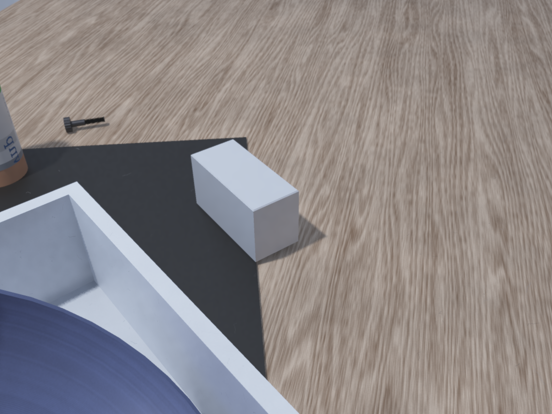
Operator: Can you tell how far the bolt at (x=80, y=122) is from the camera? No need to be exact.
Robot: Close to 54 cm.
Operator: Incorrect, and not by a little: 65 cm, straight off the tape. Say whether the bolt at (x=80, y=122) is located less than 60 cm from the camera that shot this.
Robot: no
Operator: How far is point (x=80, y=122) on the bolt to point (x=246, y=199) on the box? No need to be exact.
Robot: 30 cm
